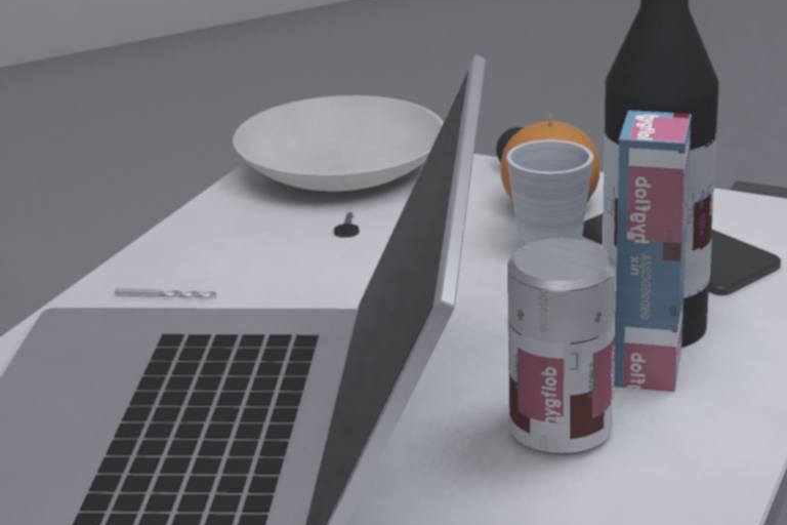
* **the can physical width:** 6.4 centimeters
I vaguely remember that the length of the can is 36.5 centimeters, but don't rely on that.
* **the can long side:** 13.3 centimeters
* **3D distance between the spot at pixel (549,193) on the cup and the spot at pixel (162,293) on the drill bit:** 30.1 centimeters
